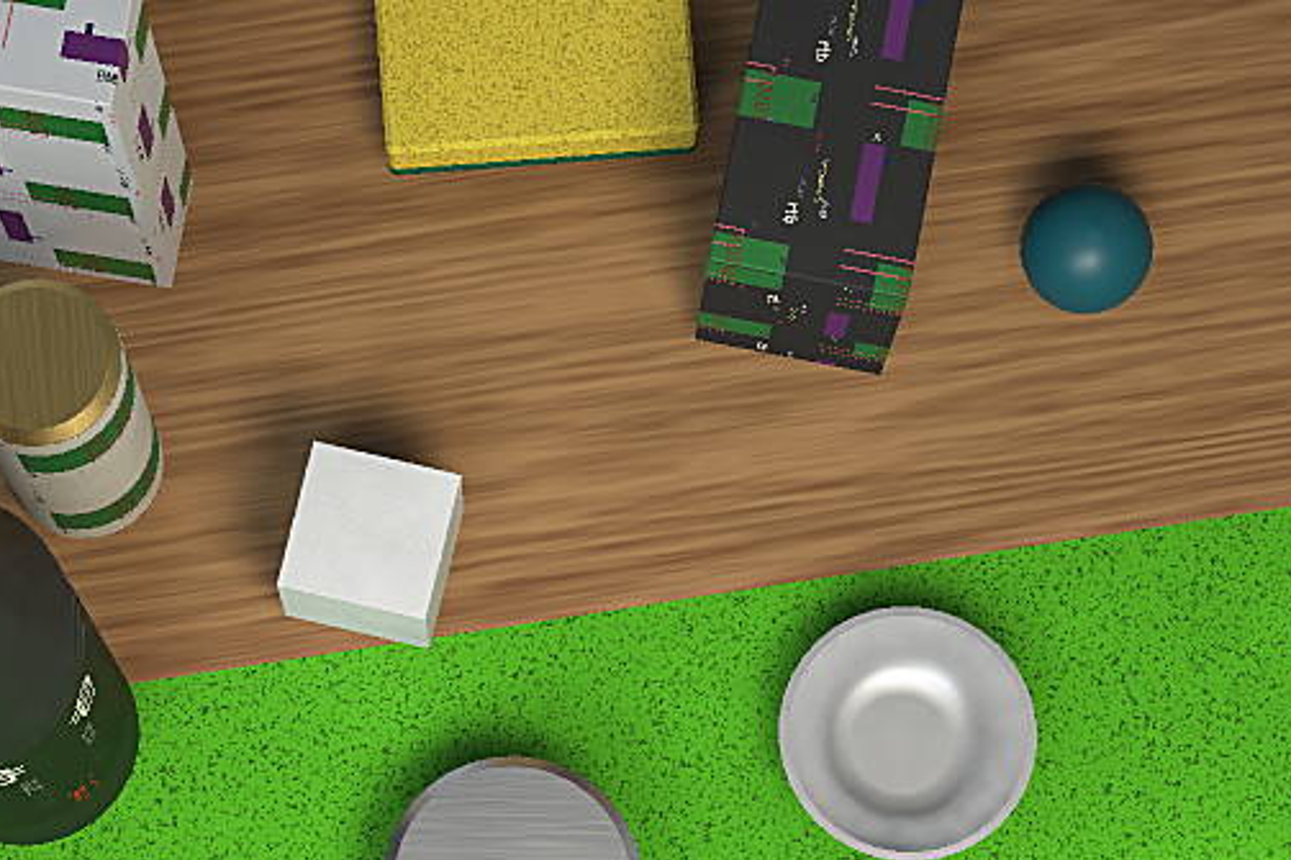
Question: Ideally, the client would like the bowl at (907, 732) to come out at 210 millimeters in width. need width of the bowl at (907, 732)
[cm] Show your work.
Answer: Distance ≈ 117.7 cm
Opposite edges: (782, 721), (1035, 746)
Span in the image = sqrt((1035 - 782)^2 + (746 - 721)^2) = 254 px
Focal length ≈ 3550 px
Actual span = distance * span in the image / focal length = 117.7 * 254 / 3550 = 8.4 cm
